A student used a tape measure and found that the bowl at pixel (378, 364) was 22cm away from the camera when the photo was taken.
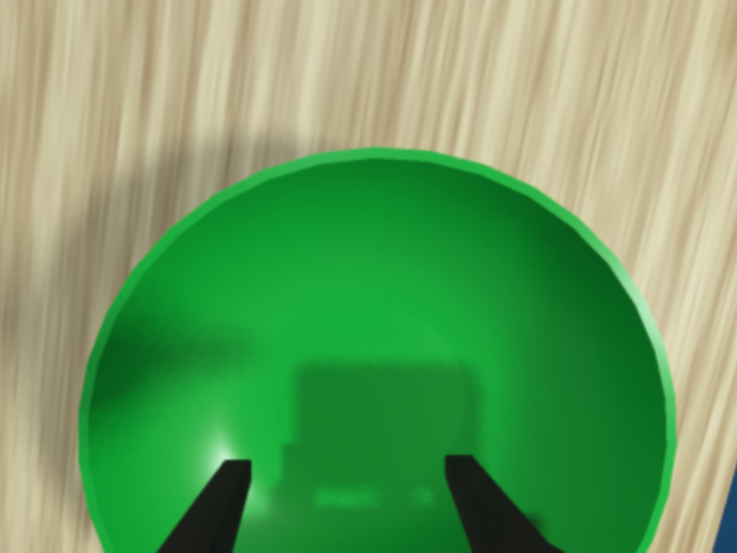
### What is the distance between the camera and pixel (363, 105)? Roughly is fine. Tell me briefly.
21cm from the camera.

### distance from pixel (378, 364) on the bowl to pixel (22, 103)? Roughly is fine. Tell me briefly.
20cm

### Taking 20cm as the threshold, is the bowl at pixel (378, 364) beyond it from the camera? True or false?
True.

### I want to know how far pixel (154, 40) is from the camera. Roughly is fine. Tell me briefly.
20cm from the camera.

